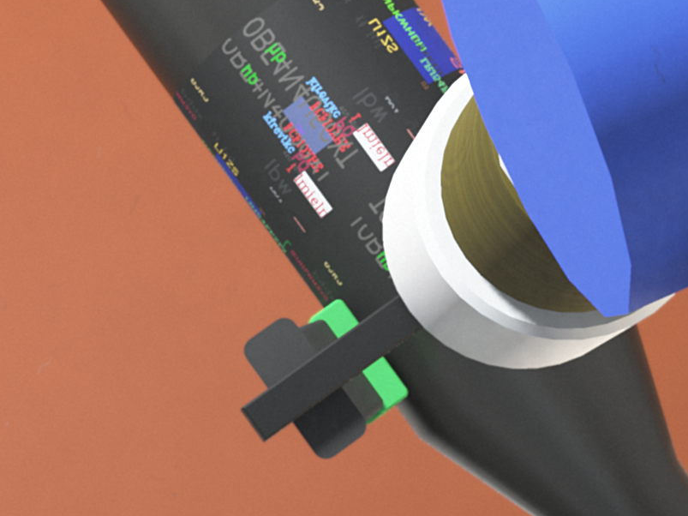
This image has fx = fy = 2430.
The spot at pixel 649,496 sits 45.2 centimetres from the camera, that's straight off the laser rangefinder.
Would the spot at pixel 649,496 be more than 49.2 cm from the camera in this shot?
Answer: No
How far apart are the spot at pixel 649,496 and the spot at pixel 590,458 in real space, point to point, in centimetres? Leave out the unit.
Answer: 1.4
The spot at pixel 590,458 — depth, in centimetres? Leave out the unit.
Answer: 44.8
